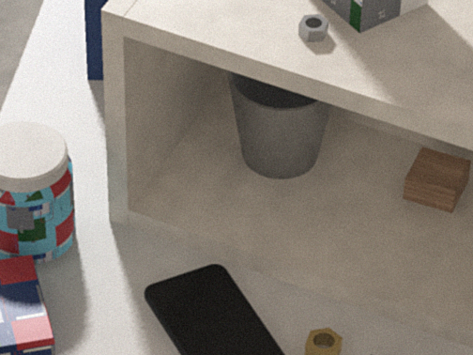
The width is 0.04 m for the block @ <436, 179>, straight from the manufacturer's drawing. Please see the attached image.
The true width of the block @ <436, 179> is 0.04 m.
